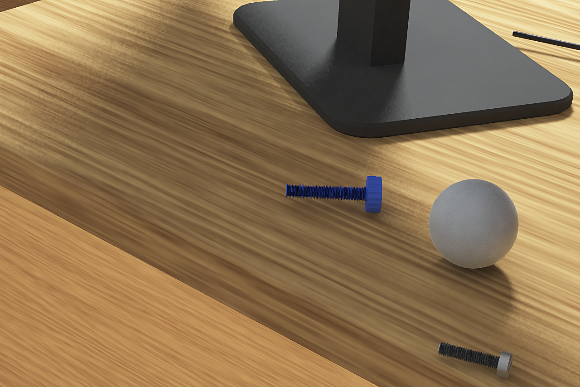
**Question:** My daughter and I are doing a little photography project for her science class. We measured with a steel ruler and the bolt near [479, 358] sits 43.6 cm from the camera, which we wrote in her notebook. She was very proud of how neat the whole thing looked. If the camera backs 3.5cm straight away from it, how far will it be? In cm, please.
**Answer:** 47.1cm

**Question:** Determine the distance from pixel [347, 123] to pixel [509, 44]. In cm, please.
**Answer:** 14.8cm

